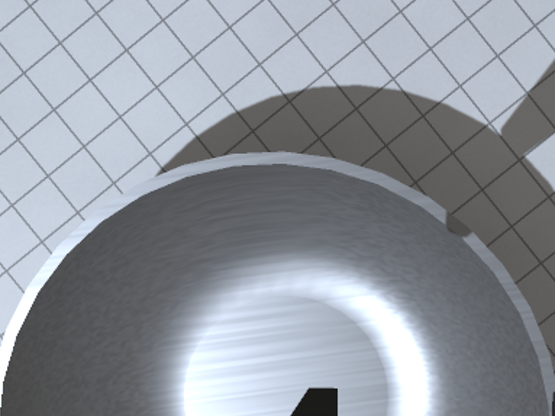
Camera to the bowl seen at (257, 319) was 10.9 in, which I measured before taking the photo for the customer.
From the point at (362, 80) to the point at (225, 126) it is 1.9 in.
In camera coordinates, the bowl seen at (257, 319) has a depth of 10.9 in.
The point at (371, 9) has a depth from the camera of 10.6 in.
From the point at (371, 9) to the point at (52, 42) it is 4.1 in.
